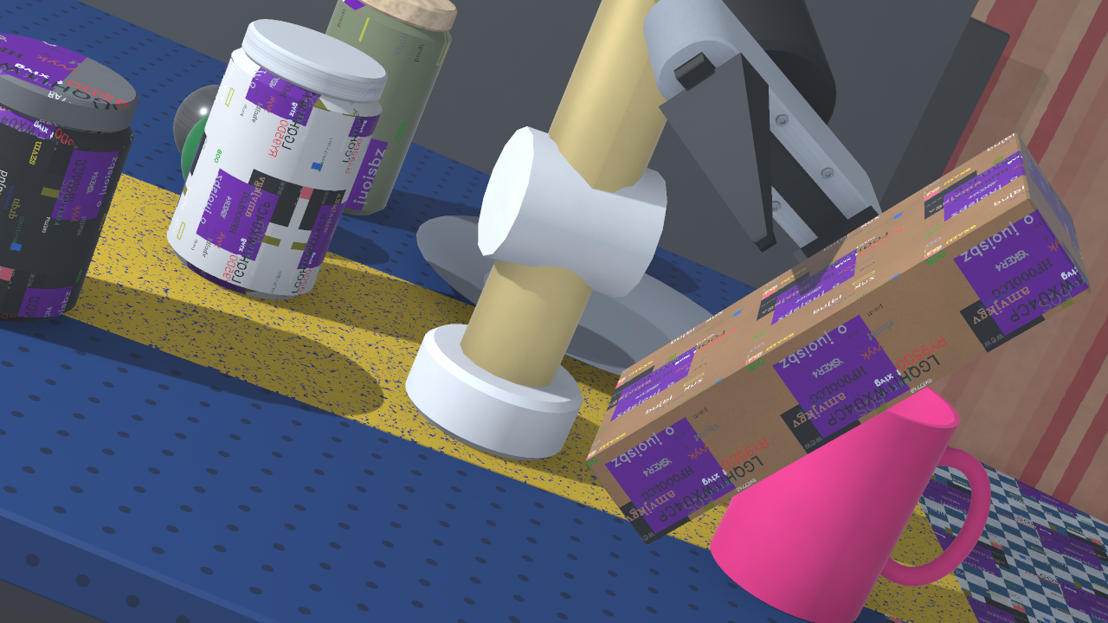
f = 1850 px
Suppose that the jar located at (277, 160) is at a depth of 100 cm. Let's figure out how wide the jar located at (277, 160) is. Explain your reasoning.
Depth = 100.0 cm, as given
Edges: (202, 133), (350, 190)
Size in pixels = √((350 - 202)² + (190 - 133)²) = 159 px
Physical size = depth · size in pixels / focal length = 100.0 · 159 / 1850 = 8.6 cm
